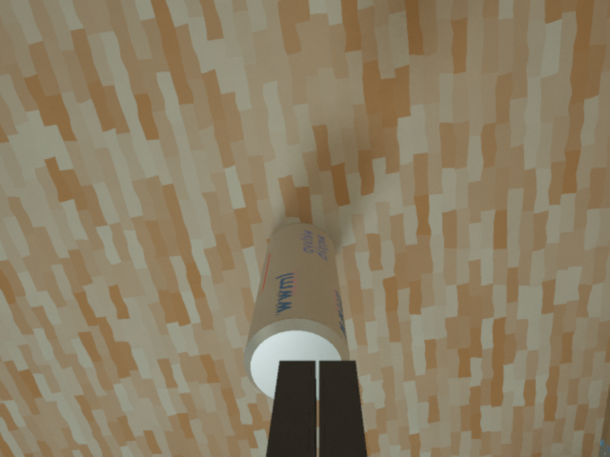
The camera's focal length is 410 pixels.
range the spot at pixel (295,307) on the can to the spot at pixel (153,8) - 21 cm
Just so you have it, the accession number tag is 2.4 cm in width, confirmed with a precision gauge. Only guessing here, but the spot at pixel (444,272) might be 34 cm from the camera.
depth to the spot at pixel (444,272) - 33 cm
